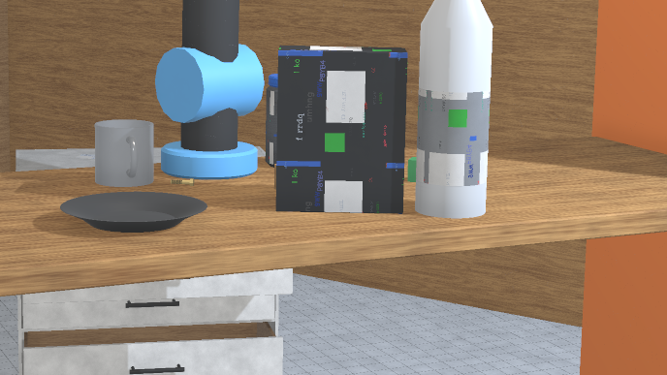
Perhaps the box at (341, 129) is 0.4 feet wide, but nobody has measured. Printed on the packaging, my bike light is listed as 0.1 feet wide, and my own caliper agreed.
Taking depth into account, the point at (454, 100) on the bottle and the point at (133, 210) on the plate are 1.3 feet apart.
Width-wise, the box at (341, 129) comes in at 0.5 feet.
